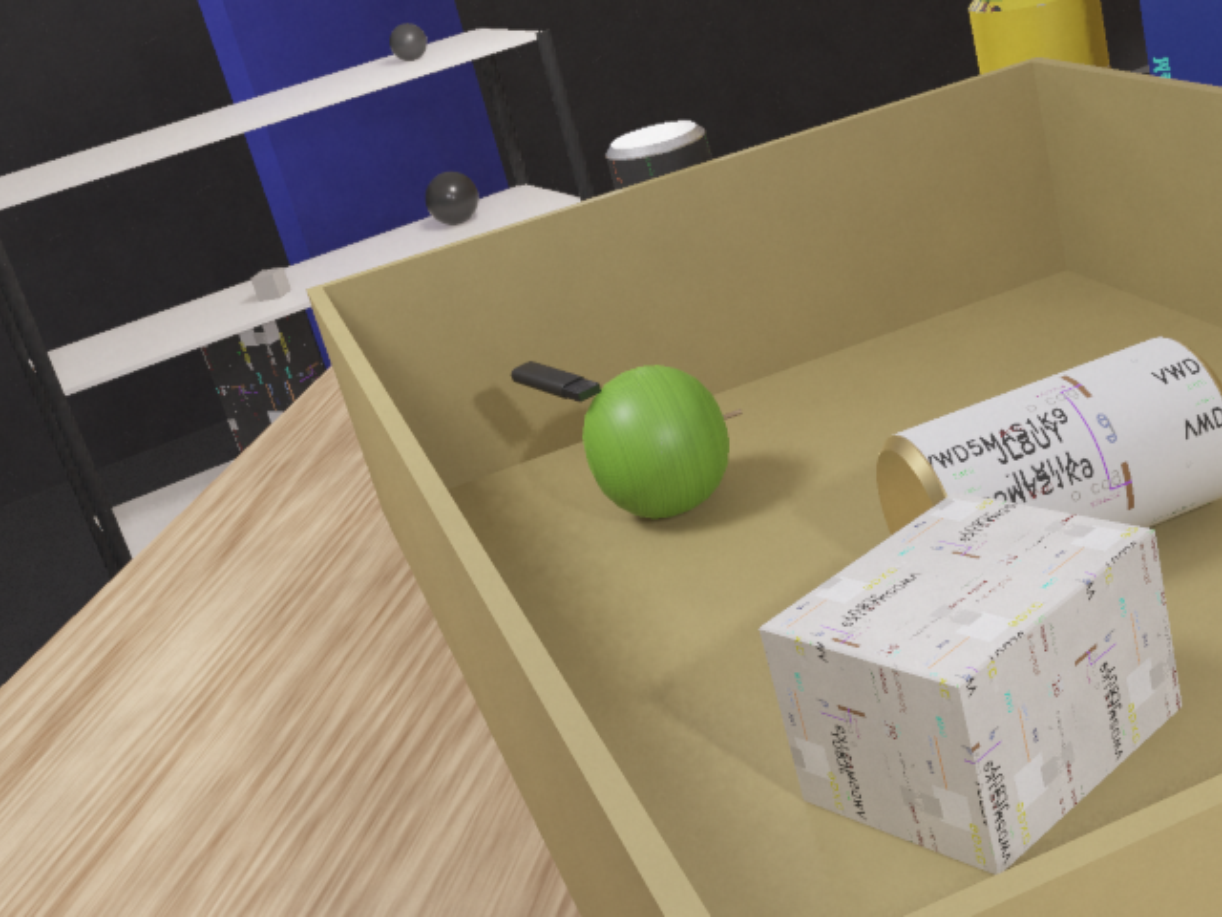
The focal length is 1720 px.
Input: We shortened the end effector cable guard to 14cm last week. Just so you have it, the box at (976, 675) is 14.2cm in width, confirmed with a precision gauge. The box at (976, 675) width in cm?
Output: 14.2
